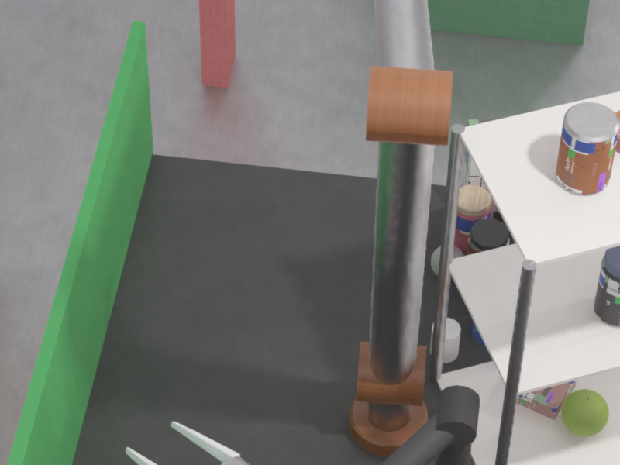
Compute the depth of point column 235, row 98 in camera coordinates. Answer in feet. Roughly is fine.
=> roughly 16 ft
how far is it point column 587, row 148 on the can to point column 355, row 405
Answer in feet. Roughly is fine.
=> roughly 2 ft
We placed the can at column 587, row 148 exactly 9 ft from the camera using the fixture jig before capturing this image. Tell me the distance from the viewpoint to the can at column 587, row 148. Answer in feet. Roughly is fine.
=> 9 ft
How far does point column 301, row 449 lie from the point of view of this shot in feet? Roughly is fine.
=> roughly 11 ft
